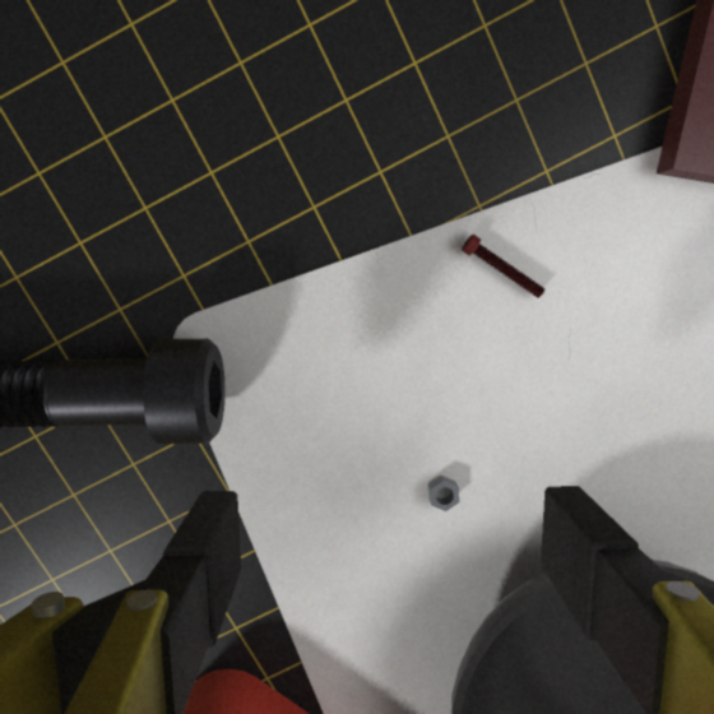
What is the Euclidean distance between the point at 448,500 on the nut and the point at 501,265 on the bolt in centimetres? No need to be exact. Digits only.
8
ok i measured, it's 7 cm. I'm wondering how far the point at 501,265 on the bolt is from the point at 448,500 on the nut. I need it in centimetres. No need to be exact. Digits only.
7
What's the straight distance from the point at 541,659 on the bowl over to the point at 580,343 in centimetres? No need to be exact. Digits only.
10
